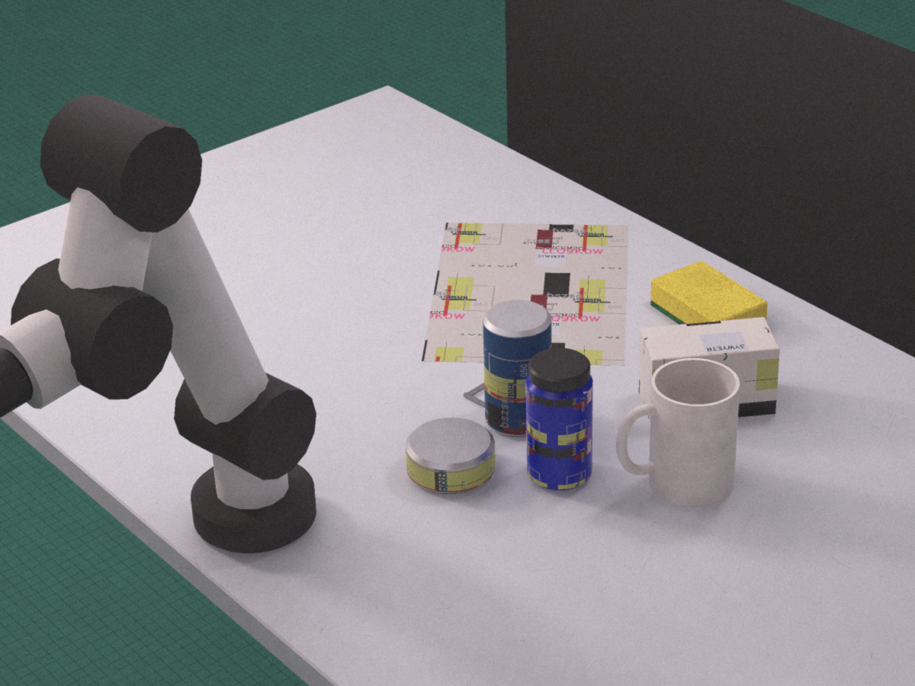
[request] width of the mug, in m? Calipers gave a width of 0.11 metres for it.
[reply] 0.11 metres
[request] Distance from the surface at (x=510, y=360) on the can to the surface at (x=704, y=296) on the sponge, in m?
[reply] 0.31 metres
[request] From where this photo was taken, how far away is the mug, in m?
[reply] 1.94 metres
